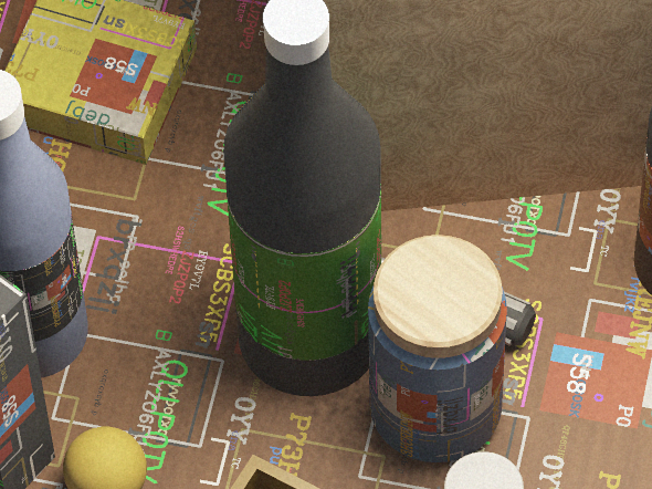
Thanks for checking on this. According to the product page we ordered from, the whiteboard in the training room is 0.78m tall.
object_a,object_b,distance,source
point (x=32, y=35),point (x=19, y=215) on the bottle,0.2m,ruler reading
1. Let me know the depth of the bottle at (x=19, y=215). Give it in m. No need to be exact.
1.6m
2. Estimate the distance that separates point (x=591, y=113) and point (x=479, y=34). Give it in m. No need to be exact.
0.1m
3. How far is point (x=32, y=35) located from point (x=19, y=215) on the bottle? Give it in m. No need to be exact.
0.2m
